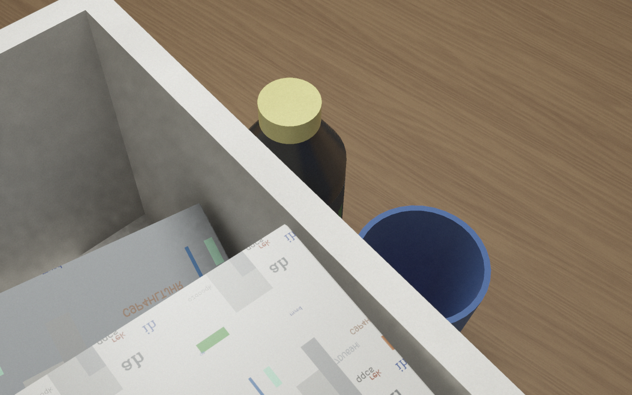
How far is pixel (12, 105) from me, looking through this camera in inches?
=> 14.5
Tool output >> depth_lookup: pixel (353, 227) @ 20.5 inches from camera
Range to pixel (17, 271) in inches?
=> 18.5
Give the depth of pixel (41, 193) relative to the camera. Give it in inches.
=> 17.3
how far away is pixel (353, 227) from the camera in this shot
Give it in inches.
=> 20.5
